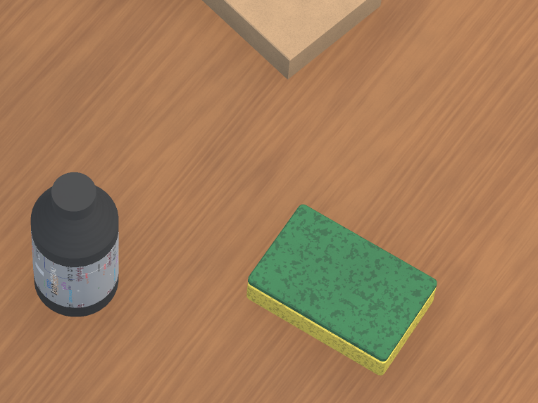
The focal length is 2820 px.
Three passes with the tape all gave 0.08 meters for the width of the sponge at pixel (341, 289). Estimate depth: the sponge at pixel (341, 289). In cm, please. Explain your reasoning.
Physical size = 8.0 cm, as given
Opposite edges: (312, 336), (368, 241)
Apparent size = sqrt((368 - 312)^2 + (336 - 241)^2) = 110 px
Depth = focal length * physical size / apparent size = 2820 * 8.0 / 110 = 205.1 cm
